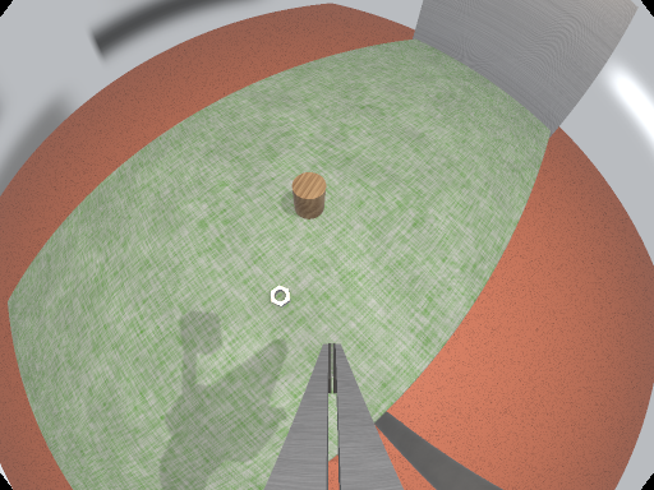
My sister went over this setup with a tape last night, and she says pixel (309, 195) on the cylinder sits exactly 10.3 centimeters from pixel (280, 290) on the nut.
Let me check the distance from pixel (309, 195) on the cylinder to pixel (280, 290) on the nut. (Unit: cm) 10.3
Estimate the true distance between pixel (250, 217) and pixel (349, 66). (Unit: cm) 43
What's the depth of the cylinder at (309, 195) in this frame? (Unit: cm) 25.6
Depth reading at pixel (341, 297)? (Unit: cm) 25.8
